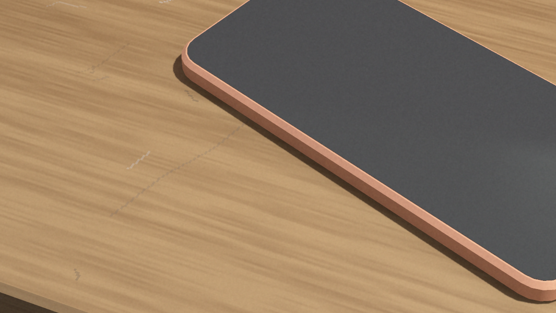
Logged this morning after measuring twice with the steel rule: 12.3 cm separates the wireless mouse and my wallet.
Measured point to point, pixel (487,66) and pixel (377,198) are 6.3 cm apart.
